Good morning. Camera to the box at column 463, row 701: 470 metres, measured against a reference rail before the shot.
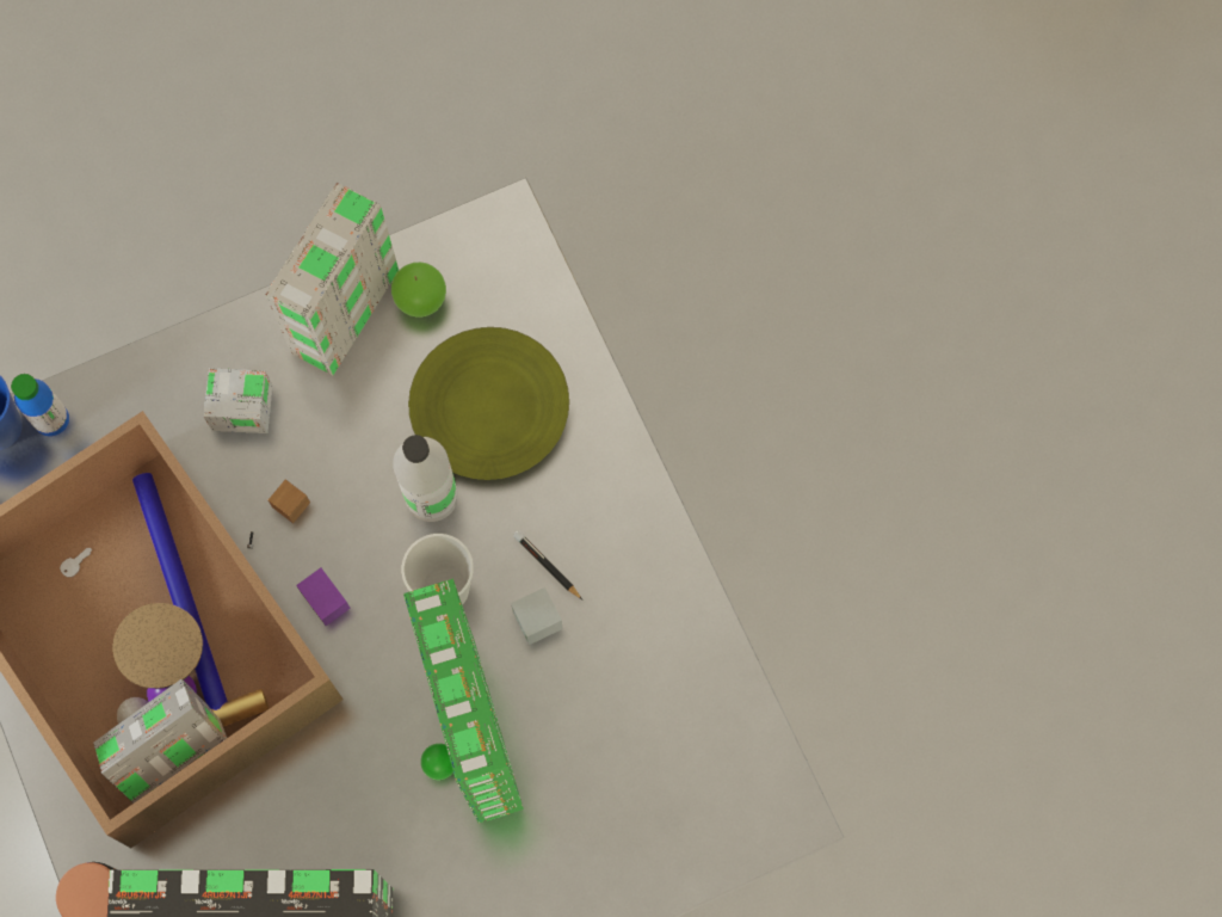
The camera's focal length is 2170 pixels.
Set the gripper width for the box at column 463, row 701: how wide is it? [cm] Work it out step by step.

470 metres can't be right, so I'll go by the picture.
Depth: about 227.3 cm
Edge pixels: (436, 709), (490, 693)
Apparent span = sqrt((490 - 436)^2 + (709 - 693)^2) = 56 px
True span = depth * apparent span / focal length = 227.3 * 56 / 2170 = 5.9 cm
